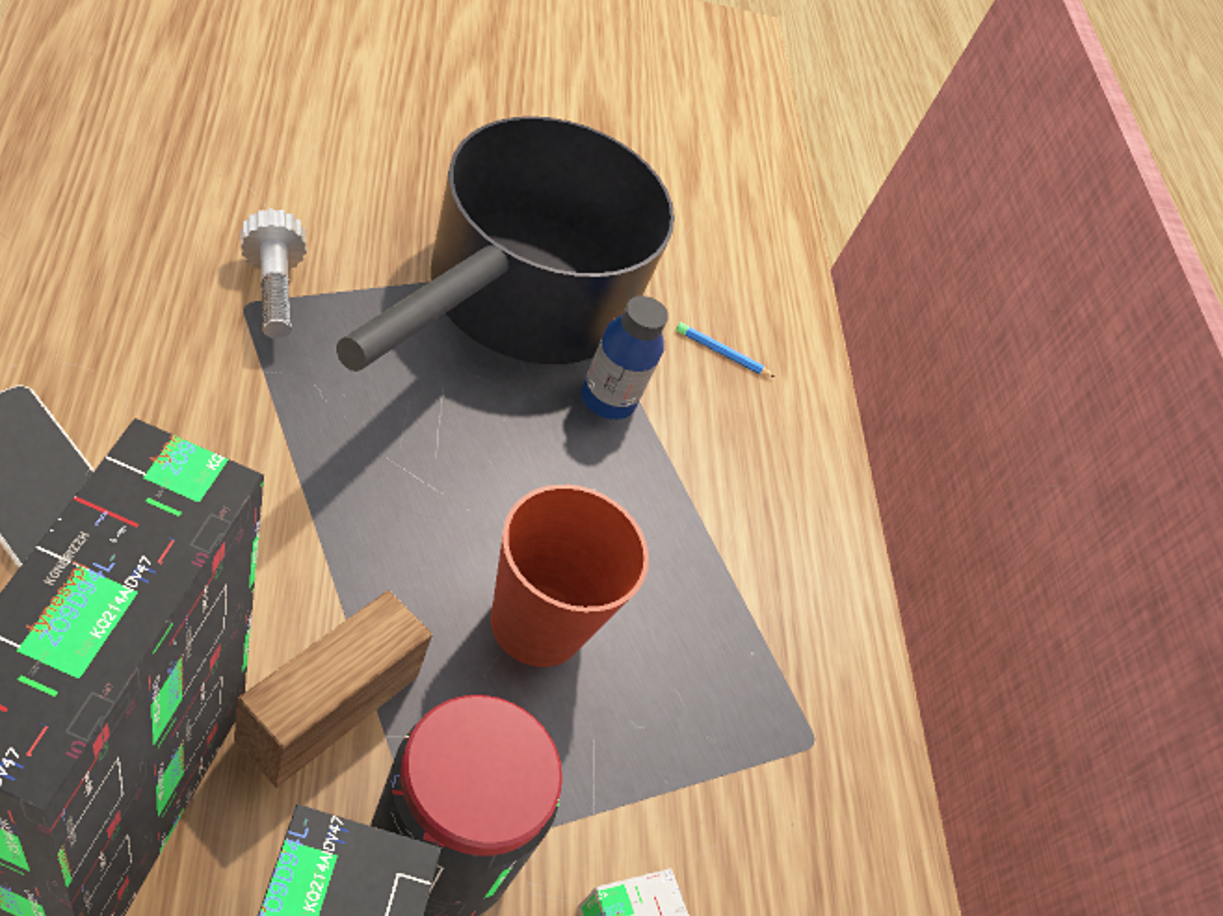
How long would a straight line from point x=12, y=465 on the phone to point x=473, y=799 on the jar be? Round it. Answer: Around 38cm
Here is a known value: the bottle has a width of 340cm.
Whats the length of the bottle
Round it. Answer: Around 9cm
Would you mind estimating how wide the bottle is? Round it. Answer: That 340cm doesn't fit this picture. I'd estimate 4cm.
